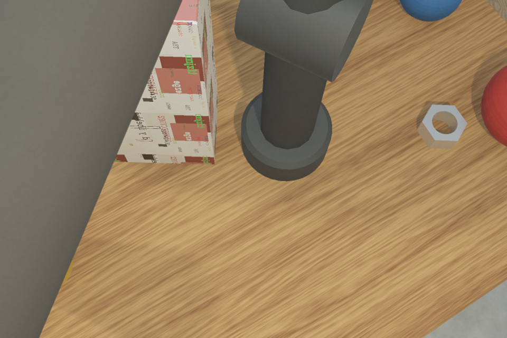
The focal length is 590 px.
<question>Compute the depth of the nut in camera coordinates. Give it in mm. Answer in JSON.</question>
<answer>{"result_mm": 493}</answer>
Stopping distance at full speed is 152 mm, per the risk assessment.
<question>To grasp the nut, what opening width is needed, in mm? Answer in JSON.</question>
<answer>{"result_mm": 32}</answer>
